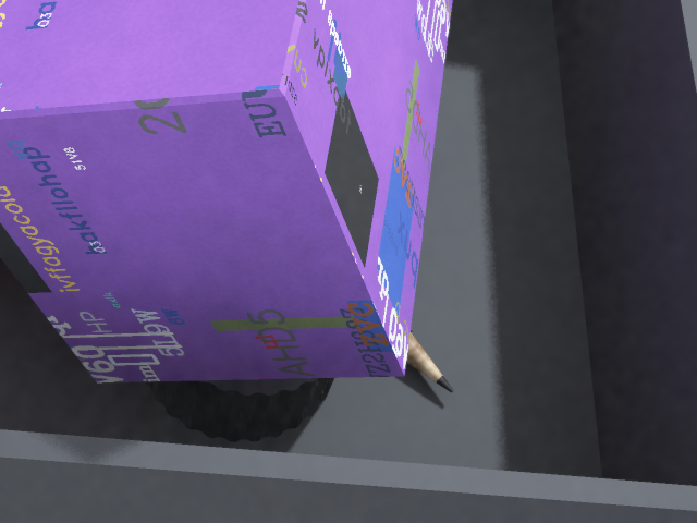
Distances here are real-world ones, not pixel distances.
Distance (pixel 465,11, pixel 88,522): 20.3 cm.
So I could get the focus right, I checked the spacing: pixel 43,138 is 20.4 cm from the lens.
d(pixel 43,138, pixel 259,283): 4.6 cm.
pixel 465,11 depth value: 37.8 cm.
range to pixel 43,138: 20.4 cm.
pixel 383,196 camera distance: 23.8 cm.
